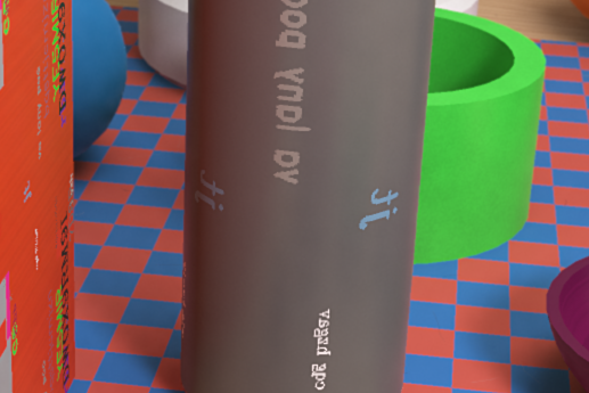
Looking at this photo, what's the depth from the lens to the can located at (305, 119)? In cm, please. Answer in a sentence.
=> It's 31.7 centimetres away.
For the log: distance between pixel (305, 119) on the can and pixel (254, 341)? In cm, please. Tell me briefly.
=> About 5.4 centimetres, straight-line.
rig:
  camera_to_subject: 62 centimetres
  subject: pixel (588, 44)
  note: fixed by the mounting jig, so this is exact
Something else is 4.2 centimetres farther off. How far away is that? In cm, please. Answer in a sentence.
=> Going by the figure you gave, it's 66.2 centimetres.
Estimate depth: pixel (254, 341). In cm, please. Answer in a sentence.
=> It's 33.8 centimetres away.
